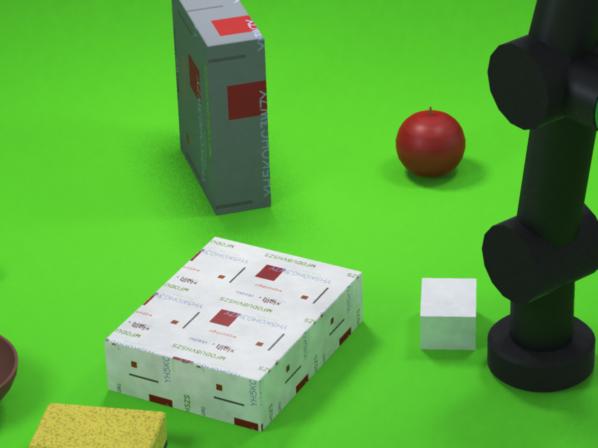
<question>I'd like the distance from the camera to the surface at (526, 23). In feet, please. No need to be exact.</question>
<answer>10</answer>
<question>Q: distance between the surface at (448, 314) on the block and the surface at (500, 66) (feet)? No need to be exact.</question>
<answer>1</answer>
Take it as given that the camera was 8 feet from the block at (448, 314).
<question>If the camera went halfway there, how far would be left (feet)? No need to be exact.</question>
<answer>4</answer>
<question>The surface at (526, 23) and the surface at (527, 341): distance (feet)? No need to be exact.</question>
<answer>3</answer>
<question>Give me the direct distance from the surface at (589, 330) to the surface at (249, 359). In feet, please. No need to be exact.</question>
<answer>1</answer>
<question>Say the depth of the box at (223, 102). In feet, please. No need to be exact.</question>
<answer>9</answer>
